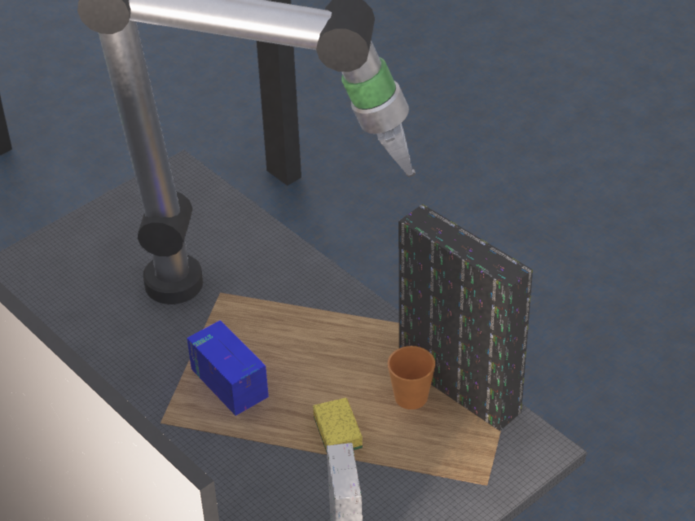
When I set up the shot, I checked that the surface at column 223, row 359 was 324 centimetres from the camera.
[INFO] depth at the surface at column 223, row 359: 324 centimetres
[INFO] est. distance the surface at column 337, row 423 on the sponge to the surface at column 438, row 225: 47 centimetres
